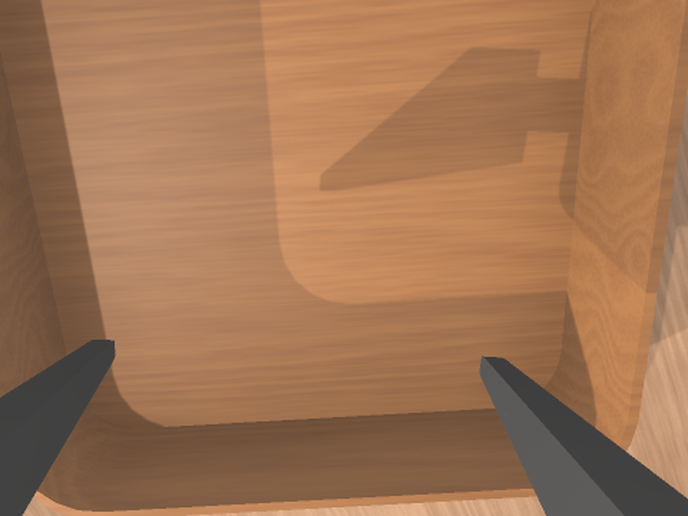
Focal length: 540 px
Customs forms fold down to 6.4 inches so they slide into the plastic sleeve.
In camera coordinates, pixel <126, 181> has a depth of 7.6 inches.
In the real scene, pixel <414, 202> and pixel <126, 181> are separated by 4.2 inches, point to point.
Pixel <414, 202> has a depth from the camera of 8.1 inches.
